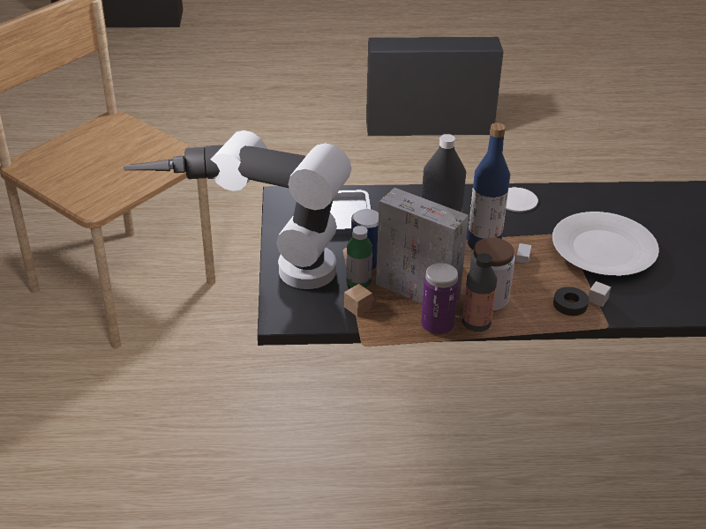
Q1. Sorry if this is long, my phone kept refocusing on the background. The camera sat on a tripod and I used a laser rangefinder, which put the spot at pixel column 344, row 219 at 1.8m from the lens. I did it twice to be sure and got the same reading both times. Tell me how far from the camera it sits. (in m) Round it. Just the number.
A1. 1.8

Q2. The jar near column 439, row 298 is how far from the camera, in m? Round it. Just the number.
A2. 1.5

